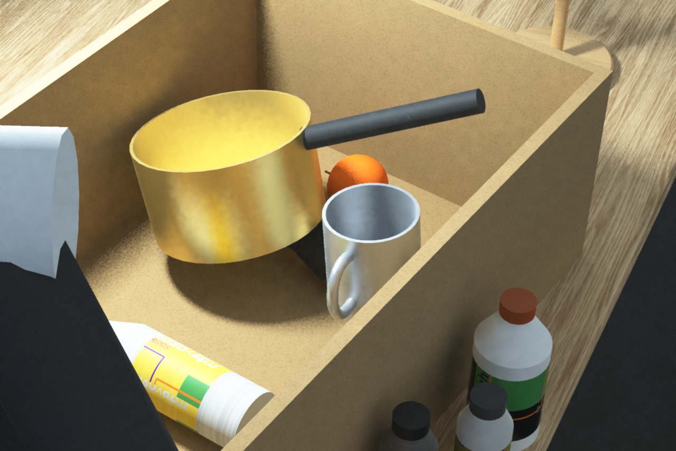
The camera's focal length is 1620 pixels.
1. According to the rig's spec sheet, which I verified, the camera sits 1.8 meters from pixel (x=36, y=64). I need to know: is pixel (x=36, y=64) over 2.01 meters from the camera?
No
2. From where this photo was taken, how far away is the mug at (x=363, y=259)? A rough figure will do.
1.37 meters
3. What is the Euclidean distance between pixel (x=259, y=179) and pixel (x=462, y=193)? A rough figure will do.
0.27 meters
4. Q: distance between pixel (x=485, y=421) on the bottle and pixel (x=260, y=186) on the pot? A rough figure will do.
0.3 meters
